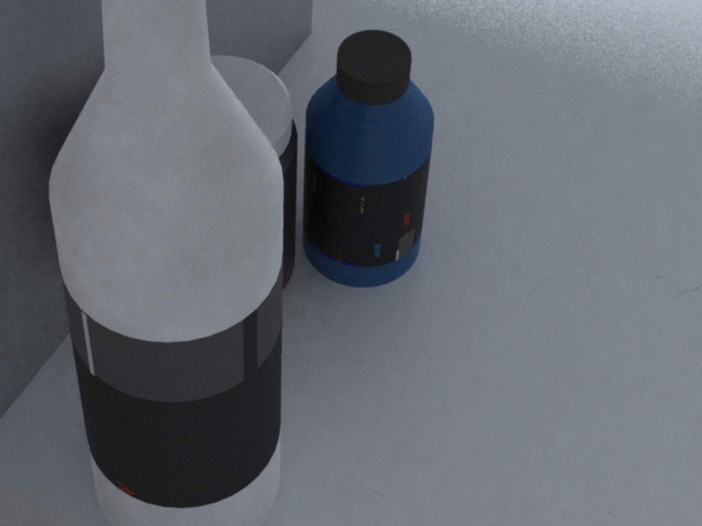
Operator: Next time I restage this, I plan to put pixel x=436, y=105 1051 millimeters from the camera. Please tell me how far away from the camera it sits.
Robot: 828 millimeters
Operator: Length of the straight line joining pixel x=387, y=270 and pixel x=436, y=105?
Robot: 113 millimeters
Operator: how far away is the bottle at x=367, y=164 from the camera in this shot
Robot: 692 millimeters
